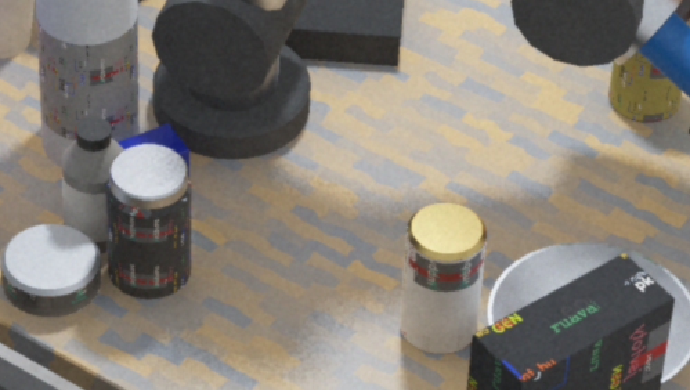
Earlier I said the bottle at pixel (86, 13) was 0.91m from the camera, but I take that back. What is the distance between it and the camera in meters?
2.54m
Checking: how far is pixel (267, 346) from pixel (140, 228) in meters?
0.15m
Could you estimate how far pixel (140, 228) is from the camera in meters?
2.51m
